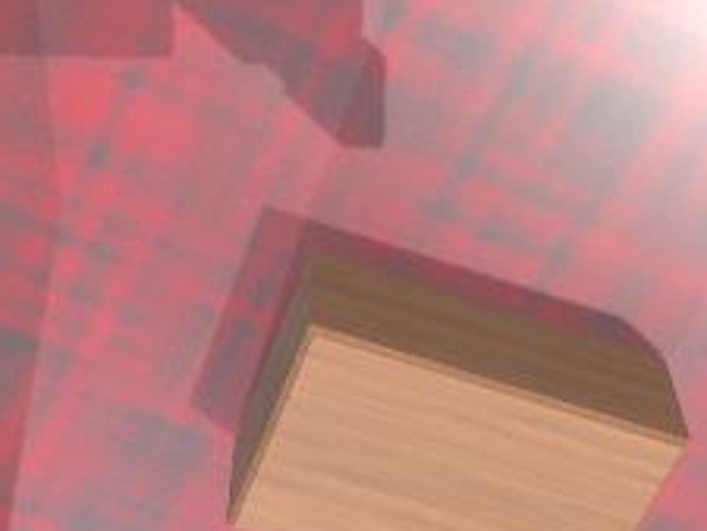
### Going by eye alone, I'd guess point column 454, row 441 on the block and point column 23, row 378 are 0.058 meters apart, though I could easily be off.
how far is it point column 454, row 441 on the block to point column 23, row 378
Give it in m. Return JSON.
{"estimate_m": 0.061}

